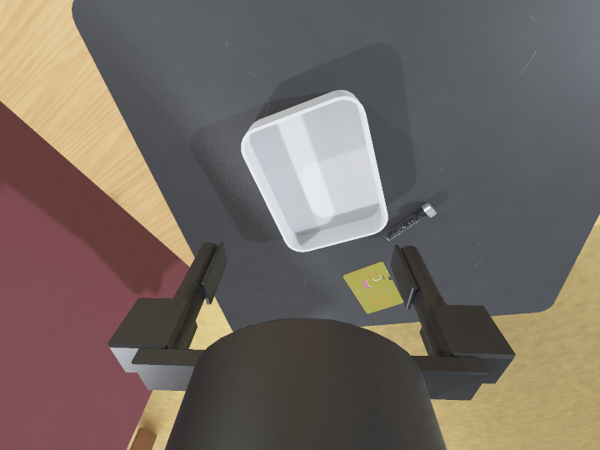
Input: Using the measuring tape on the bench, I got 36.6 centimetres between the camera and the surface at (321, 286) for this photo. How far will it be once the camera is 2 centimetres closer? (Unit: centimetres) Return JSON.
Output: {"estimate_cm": 34.6}
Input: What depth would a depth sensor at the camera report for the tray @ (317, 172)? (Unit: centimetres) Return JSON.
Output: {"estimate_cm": 27.1}
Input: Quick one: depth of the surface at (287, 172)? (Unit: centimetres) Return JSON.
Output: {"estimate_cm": 27.3}
